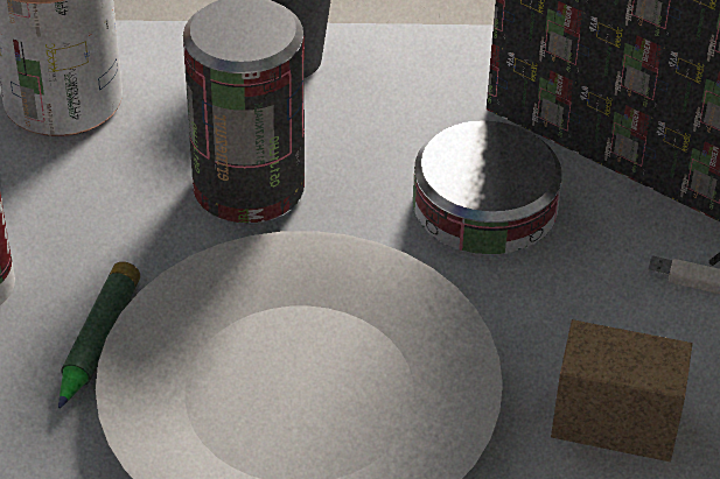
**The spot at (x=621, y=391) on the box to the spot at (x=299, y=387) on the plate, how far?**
Approx. 0.17 m

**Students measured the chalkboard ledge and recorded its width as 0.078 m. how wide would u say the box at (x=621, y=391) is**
Approx. 0.061 m

